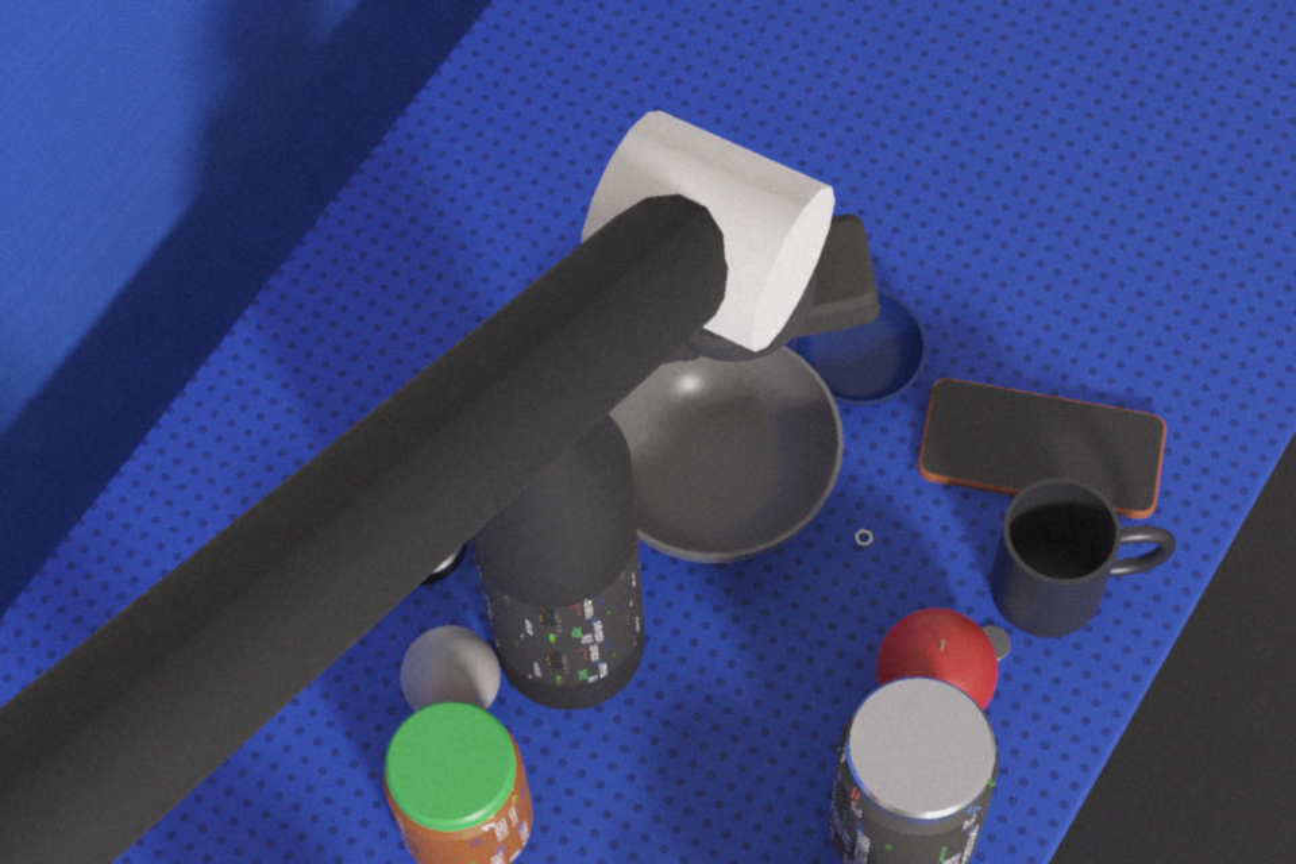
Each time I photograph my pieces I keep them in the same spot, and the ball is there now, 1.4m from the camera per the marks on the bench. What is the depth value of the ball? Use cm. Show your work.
Depth ≈ 140.0 cm (from the question)
No estimate is needed, so the answer is 140.0 cm.
